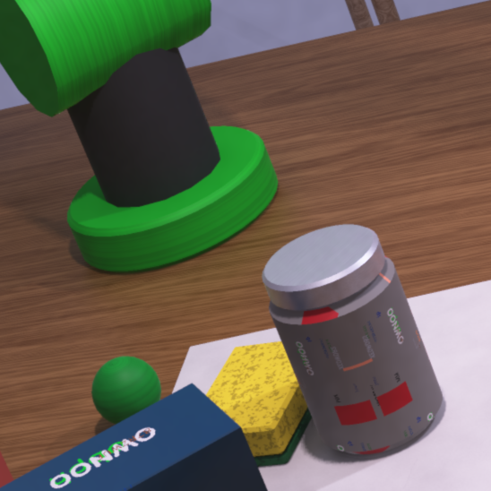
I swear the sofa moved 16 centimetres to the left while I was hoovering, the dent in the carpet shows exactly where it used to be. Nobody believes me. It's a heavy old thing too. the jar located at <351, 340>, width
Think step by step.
Distance from the camera ≈ 109.0 cm
Endpoints: (291, 364), (412, 316)
Size in pixels = √((412 − 291)² + (364 − 316)²) = 130 px
Focal length ≈ 2140 px
Physical size = distance from the camera × size in pixels / focal length = 109.0 × 130 / 2140 = 6.6 cm
